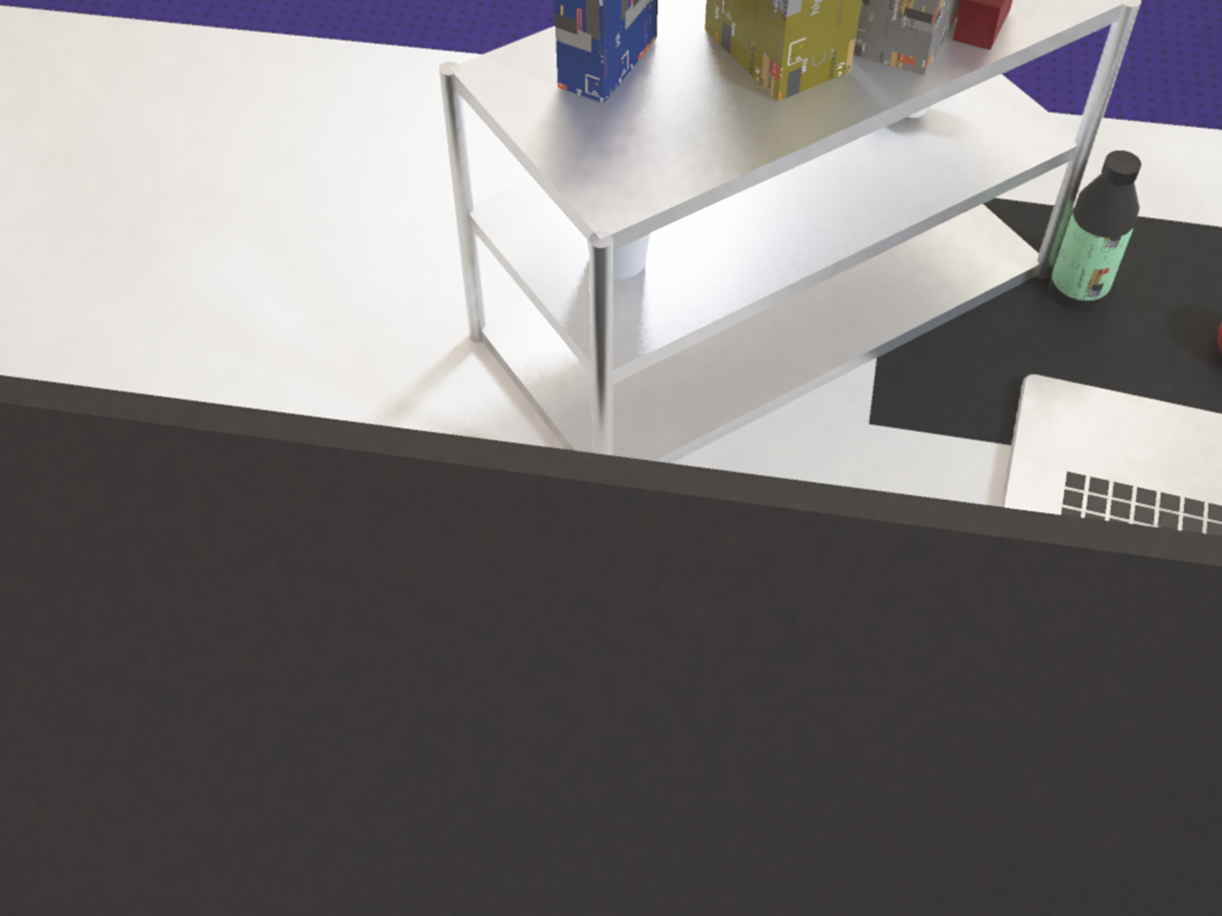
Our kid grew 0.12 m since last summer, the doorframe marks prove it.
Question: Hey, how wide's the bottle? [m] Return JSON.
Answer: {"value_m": 0.05}

